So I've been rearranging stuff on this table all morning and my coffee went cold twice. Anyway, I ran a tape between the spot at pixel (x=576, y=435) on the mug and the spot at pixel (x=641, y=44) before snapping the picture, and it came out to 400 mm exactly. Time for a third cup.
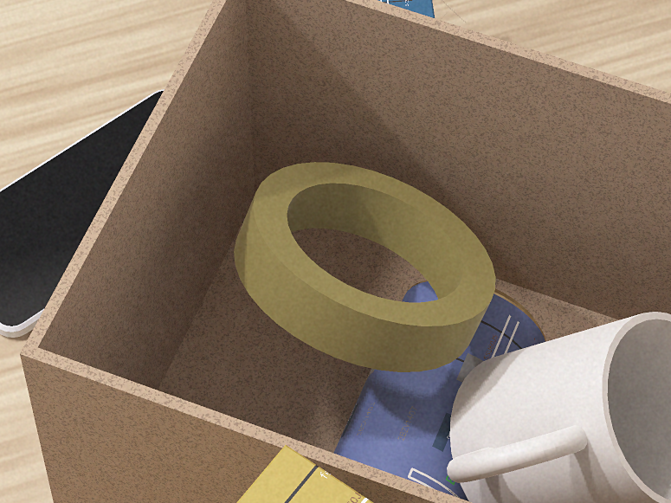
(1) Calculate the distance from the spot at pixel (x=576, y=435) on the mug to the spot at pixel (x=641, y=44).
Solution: 400 mm.
